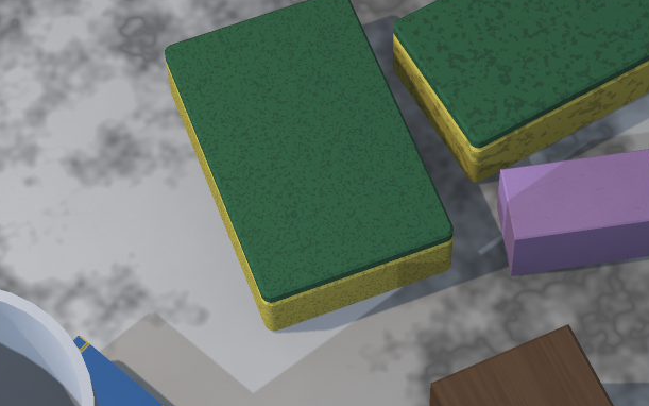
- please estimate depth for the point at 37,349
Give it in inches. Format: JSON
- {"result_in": 23.5}
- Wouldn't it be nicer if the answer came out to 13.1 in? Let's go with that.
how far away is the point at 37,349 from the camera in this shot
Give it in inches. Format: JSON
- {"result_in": 23.5}
